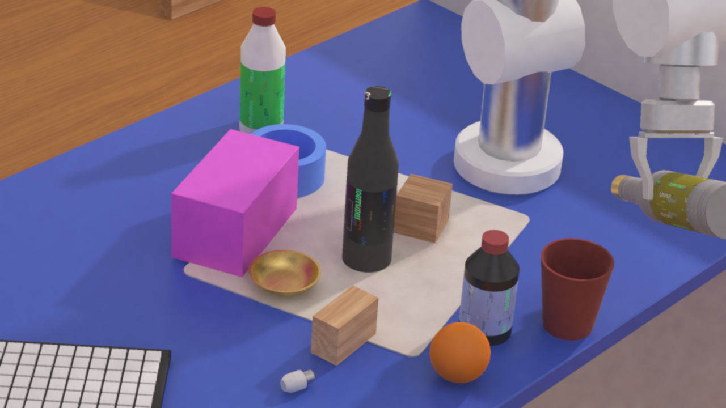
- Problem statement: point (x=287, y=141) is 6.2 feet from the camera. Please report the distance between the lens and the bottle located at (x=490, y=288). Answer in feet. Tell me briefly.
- 5.3 feet.
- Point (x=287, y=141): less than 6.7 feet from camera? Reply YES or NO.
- YES.
